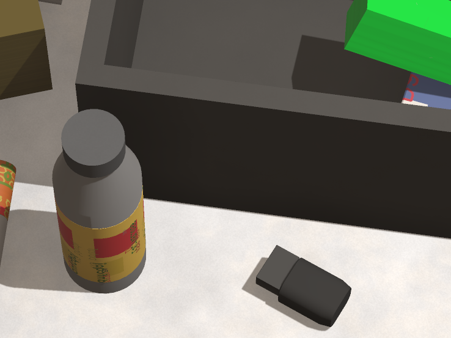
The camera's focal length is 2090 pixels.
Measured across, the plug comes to 2.6 cm.
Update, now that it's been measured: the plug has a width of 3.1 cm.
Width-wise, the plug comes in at 3.1 cm.
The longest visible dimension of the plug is 5.7 cm.
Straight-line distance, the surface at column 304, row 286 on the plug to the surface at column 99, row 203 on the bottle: 15.8 cm.
